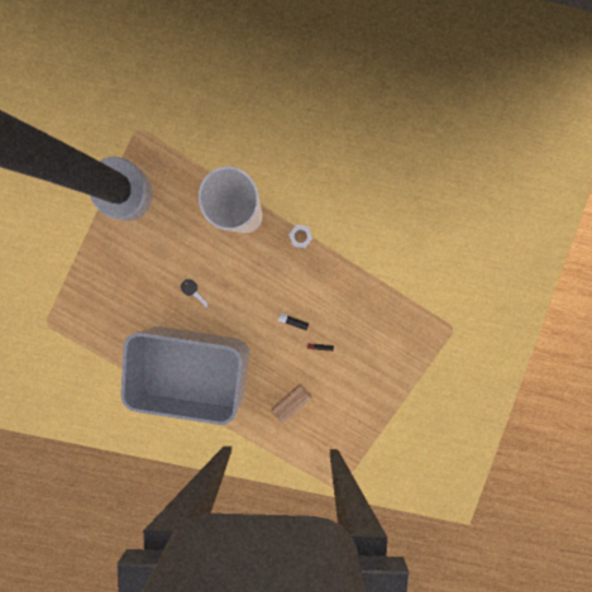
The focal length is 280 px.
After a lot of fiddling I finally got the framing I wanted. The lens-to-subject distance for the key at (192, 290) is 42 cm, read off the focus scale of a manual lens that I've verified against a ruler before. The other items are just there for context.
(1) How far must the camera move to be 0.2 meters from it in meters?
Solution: 0.22
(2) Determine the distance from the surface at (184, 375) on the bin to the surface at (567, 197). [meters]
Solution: 0.622
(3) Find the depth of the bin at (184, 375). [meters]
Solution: 0.43
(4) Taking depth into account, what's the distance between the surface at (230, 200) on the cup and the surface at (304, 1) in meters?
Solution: 0.269
